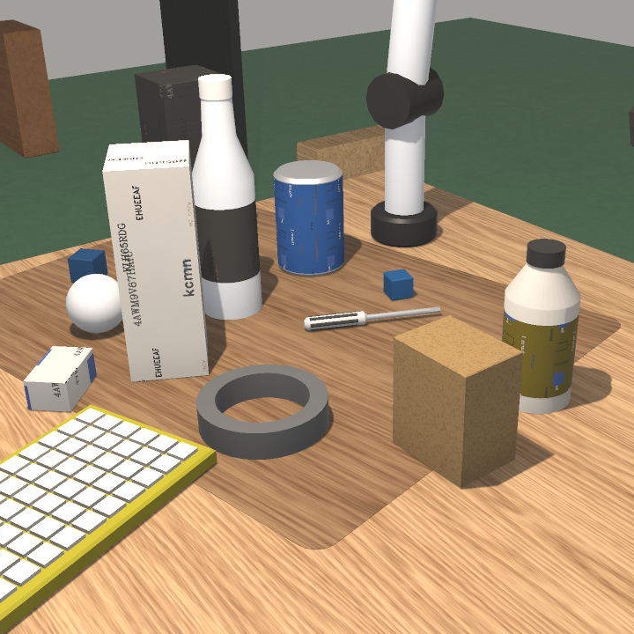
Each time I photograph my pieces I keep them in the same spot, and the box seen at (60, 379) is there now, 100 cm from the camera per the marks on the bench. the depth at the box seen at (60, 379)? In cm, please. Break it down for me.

Depth = 100.0 cm (your figure)
Answer: 100.0 cm
